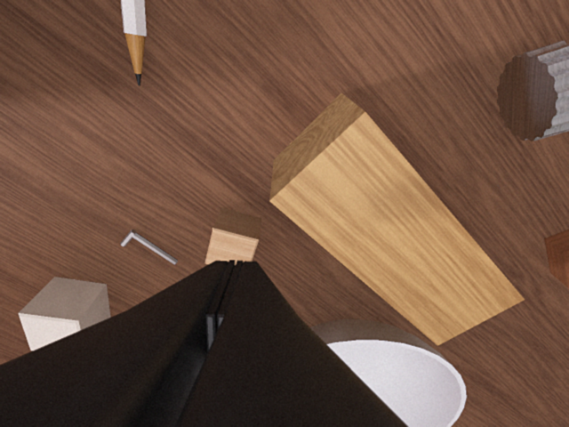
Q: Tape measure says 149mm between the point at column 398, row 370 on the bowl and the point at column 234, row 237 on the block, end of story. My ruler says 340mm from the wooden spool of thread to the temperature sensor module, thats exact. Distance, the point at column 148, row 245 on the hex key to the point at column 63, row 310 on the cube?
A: 52mm
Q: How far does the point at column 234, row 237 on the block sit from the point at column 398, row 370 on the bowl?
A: 149mm
